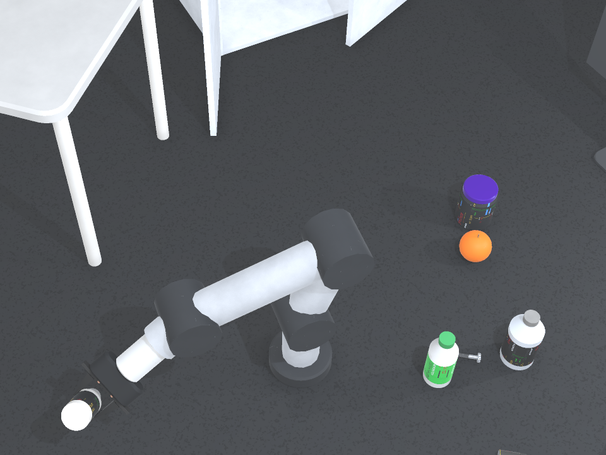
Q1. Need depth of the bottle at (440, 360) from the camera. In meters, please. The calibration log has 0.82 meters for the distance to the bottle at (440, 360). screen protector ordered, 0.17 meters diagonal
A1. 0.82

